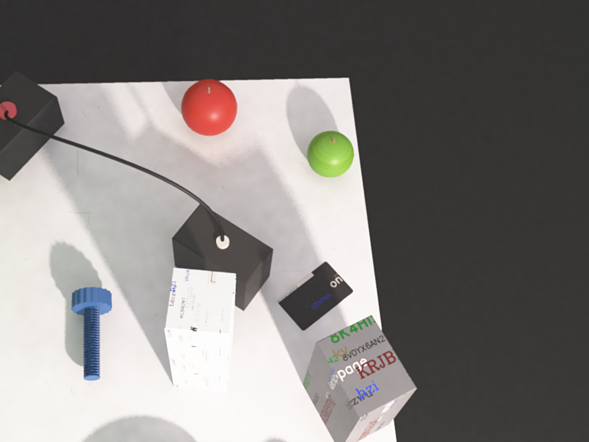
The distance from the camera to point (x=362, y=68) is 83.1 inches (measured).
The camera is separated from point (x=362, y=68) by 83.1 inches.
